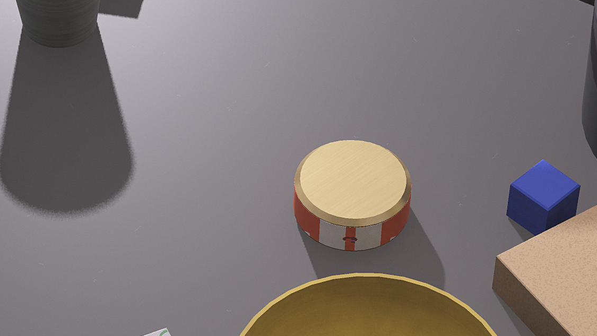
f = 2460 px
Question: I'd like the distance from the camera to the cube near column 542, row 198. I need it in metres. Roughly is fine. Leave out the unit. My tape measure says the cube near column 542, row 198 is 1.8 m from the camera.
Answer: 1.8

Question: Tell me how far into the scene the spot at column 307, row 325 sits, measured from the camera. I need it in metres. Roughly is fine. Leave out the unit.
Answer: 1.7

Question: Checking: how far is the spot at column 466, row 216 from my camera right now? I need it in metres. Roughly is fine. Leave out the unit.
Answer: 1.8

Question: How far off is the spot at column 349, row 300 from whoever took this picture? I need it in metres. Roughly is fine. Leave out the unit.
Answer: 1.7

